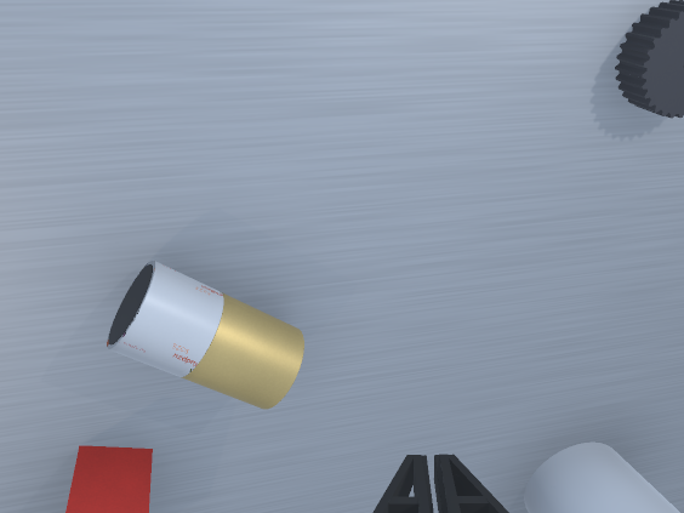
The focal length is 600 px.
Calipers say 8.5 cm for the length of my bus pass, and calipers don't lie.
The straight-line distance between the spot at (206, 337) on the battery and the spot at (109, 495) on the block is 8.2 cm.
